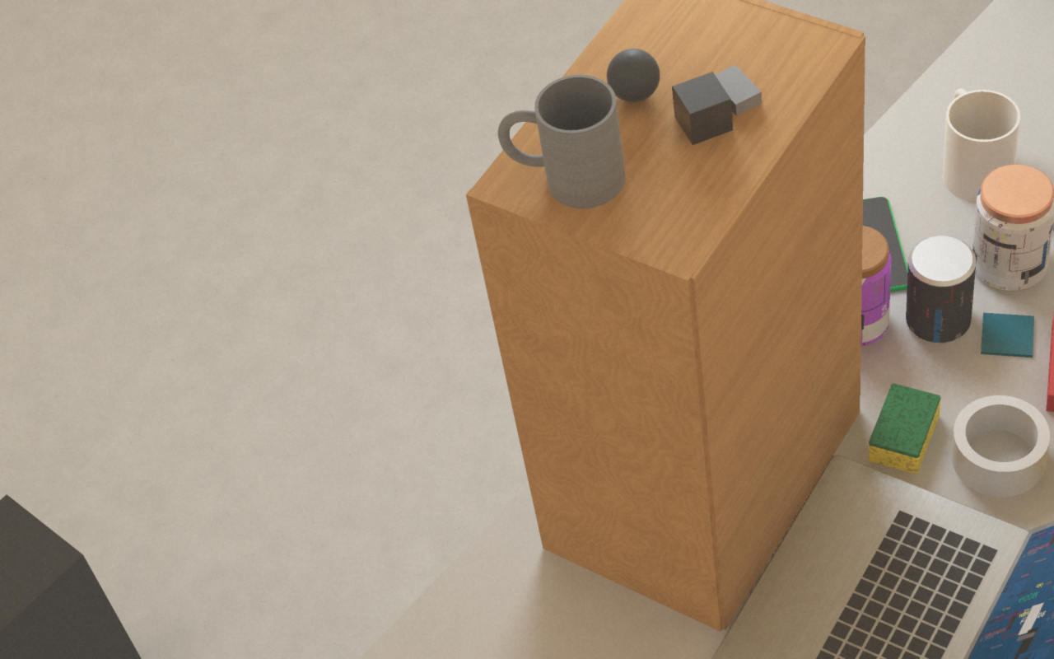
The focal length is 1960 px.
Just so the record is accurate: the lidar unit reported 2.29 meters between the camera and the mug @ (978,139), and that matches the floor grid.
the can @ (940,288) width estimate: 0.07 meters.
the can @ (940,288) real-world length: 0.13 meters.
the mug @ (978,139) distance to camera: 2.29 meters.
